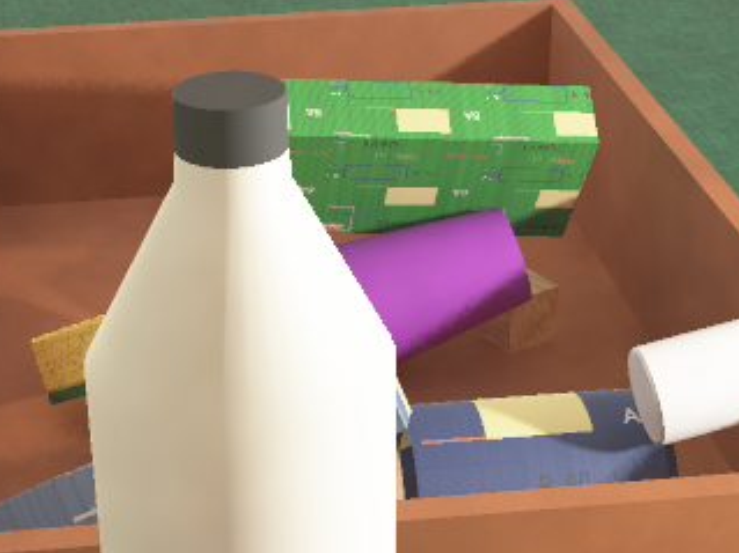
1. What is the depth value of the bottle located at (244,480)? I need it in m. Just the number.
0.46
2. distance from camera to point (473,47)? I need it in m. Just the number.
1.173
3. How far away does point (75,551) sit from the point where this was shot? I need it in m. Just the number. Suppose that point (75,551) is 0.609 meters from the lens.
0.609
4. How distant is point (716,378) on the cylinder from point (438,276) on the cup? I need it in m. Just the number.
0.226
